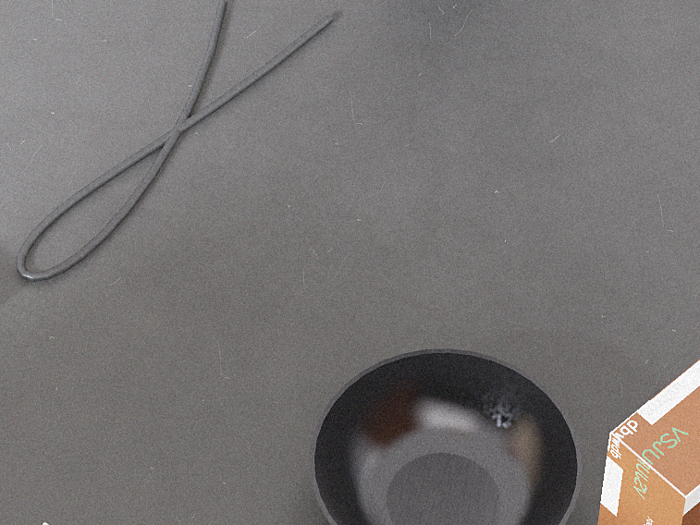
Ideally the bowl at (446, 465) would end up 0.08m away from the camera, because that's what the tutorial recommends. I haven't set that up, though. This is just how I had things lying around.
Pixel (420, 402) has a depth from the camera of 2.55m.
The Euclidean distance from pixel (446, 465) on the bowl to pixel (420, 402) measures 0.04m.
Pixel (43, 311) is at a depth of 2.6m.
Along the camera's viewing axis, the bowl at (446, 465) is 2.54m out.
